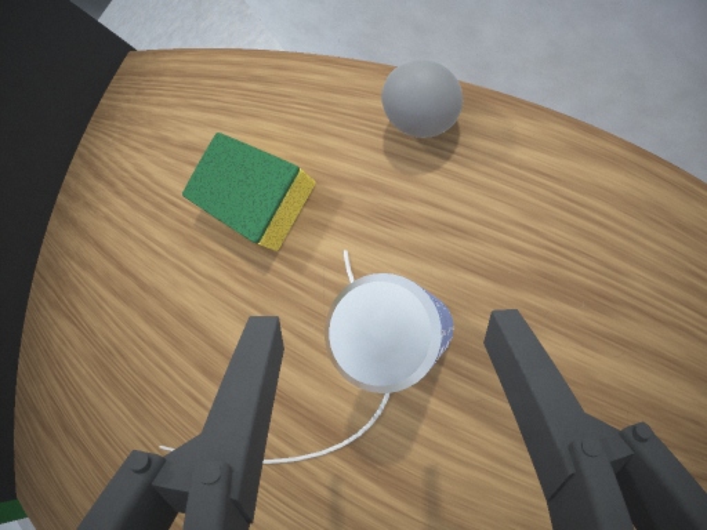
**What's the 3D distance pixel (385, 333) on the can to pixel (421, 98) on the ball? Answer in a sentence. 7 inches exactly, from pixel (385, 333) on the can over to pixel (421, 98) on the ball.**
A straight line from pixel (385, 333) on the can to pixel (421, 98) on the ball would be 7 inches long.

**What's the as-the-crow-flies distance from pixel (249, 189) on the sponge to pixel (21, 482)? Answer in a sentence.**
The direct distance between pixel (249, 189) on the sponge and pixel (21, 482) works out to 36.9 inches.

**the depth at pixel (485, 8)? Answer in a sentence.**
Pixel (485, 8) has a depth from the camera of 18.5 inches.

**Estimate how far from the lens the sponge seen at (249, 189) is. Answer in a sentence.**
The scene depth at the sponge seen at (249, 189) is 11.8 inches.

